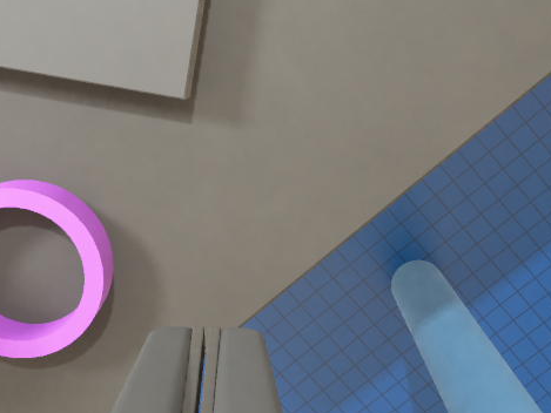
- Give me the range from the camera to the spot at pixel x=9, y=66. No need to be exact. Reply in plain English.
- Approximately 35cm.
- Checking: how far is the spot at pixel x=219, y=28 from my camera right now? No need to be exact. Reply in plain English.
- It's roughly 37cm from the lens.
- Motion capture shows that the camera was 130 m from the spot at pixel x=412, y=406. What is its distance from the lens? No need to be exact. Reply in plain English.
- 130 m can't be right. It looks like about 129cm.
